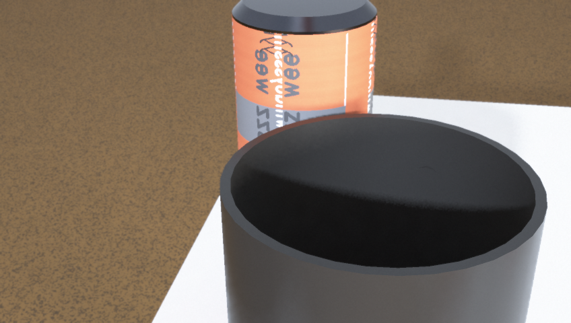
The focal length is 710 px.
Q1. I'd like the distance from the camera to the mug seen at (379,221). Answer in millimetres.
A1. around 257 mm

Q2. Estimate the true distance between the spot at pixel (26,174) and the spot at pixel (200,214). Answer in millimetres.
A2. around 300 mm

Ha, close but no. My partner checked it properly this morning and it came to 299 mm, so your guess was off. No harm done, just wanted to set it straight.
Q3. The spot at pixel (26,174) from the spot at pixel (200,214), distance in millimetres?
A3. 299 mm

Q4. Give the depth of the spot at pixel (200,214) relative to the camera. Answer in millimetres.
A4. around 958 mm

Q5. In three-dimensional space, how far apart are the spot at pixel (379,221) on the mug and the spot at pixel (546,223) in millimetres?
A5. around 151 mm

